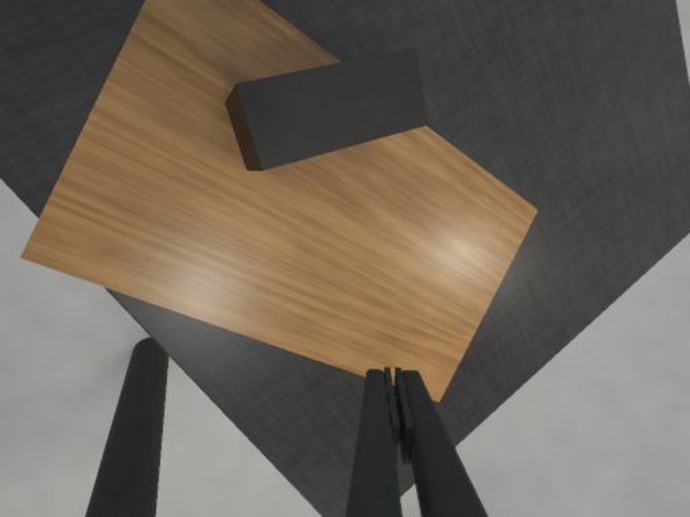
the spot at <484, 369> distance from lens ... 39.8 cm
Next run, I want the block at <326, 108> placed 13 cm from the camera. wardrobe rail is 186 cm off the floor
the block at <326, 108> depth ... 22.1 cm
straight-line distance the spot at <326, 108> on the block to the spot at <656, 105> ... 39.5 cm
